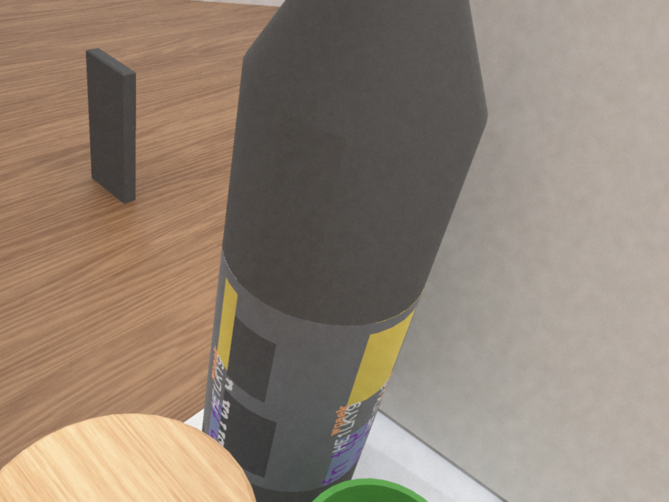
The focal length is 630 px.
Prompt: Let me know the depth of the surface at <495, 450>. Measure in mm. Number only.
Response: 358

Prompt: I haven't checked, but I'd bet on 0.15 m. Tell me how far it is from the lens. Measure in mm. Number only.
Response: 358

